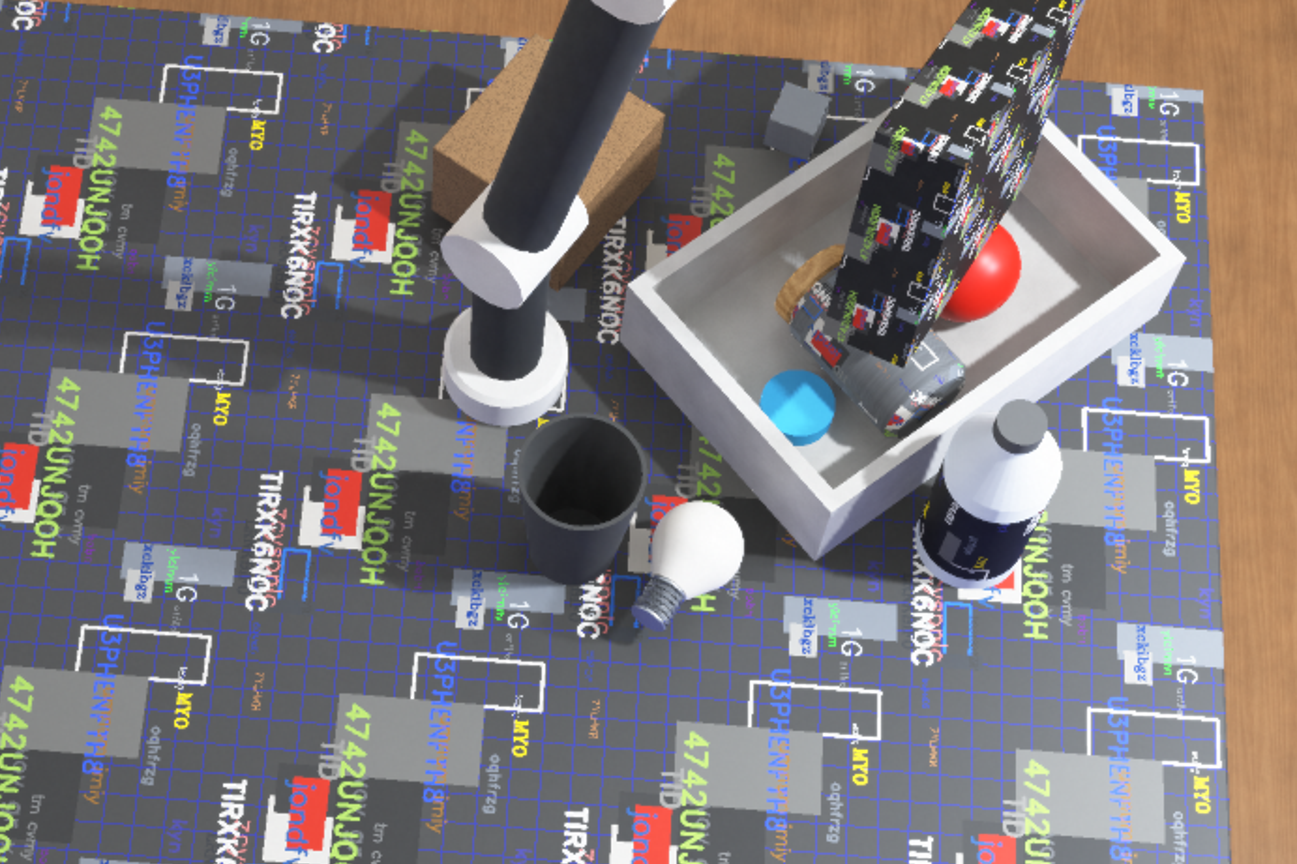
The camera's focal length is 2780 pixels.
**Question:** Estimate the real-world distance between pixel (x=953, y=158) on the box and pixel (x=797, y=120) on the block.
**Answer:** 0.3 metres

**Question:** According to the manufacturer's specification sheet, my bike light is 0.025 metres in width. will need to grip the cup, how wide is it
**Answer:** 0.08 metres

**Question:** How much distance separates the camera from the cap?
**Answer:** 1.8 metres

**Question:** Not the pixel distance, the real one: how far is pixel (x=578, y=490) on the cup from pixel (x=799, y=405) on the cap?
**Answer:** 0.16 metres

